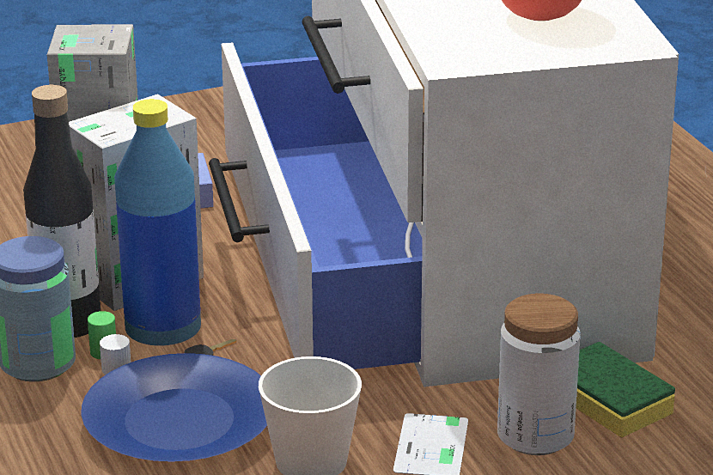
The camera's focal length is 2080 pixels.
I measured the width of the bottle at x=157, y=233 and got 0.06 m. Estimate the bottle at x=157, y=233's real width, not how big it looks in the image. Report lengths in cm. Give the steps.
Actual size: about 6.0 cm (as stated)
So the width is 6.0 cm.
